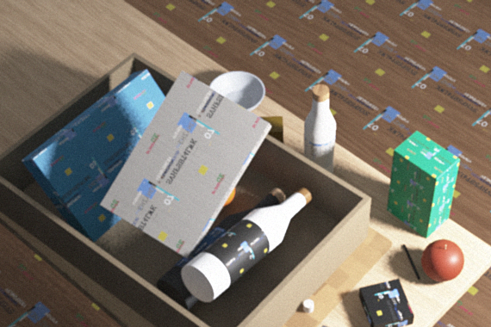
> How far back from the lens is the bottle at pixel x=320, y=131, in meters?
The distance between the lens and the bottle at pixel x=320, y=131 is 2.01m.
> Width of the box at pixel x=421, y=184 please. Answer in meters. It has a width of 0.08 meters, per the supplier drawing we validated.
Width-wise, the box at pixel x=421, y=184 comes in at 0.08m.
